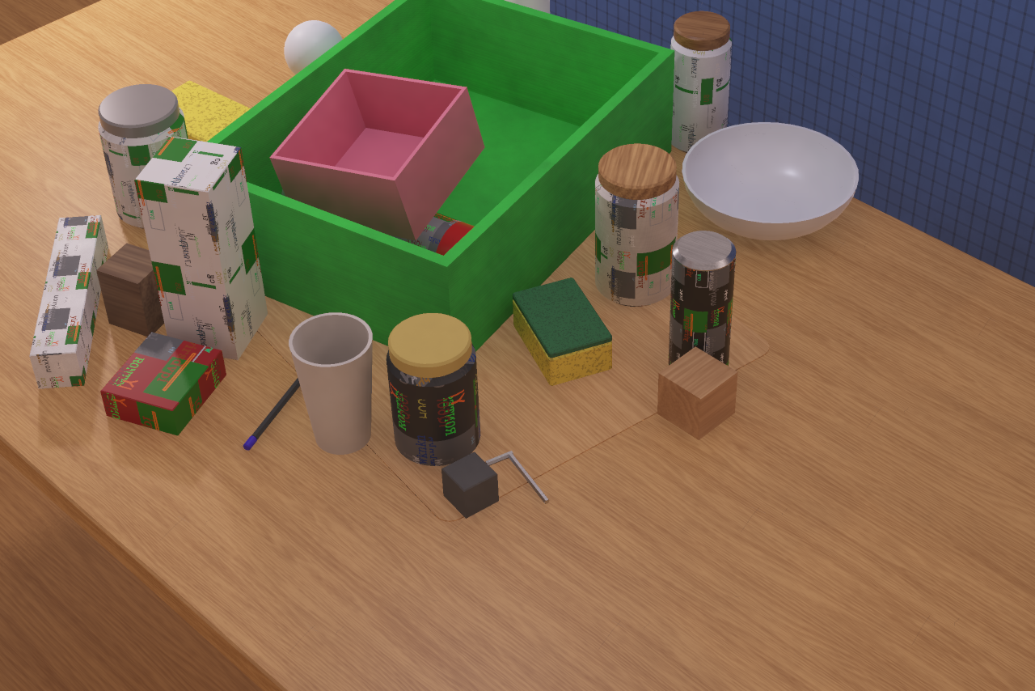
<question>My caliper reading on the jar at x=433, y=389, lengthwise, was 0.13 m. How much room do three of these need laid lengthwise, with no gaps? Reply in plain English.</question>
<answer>Going by the figure you gave, it's 0.39 m.</answer>
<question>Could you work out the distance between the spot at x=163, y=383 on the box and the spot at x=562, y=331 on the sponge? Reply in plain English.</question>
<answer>The 3D distance between the spot at x=163, y=383 on the box and the spot at x=562, y=331 on the sponge comes to 0.35 m.</answer>
